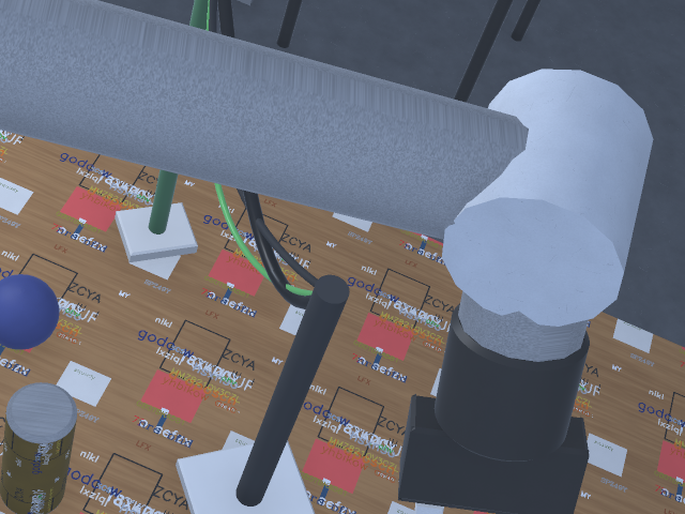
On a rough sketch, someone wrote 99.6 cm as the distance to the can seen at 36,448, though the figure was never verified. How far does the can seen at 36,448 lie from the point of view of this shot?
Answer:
98.6 cm.
